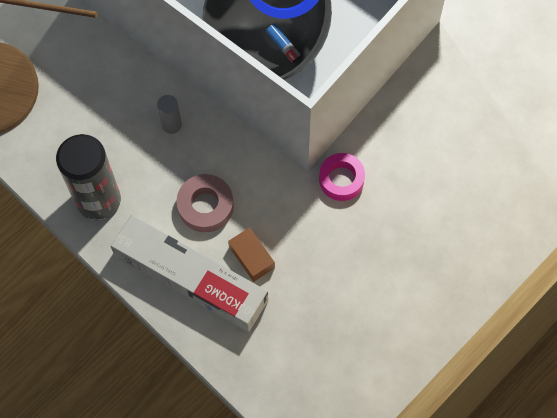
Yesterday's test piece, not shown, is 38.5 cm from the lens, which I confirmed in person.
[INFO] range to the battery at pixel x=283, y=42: 140.2 cm.
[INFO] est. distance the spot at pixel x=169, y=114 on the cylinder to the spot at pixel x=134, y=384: 81.9 cm.
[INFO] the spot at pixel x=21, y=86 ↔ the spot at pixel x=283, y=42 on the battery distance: 32.1 cm.
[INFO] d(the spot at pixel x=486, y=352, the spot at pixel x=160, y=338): 45.5 cm.
